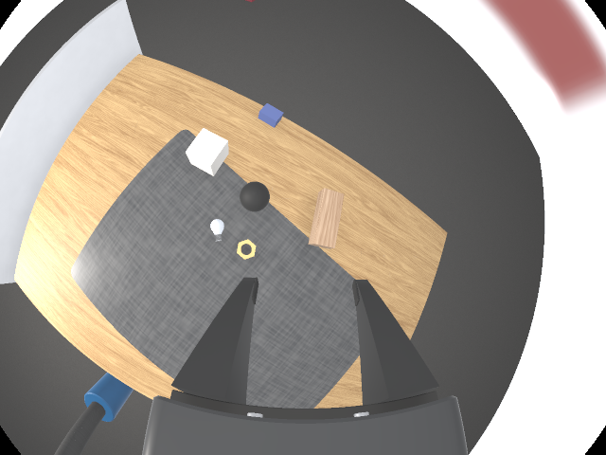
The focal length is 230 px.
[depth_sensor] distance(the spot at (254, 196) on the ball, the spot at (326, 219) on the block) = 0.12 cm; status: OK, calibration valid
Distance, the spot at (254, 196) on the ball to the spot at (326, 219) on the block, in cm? That 0.12 cm doesn't fit this picture. I'd estimate 14 cm.
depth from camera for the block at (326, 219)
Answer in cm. ~42 cm
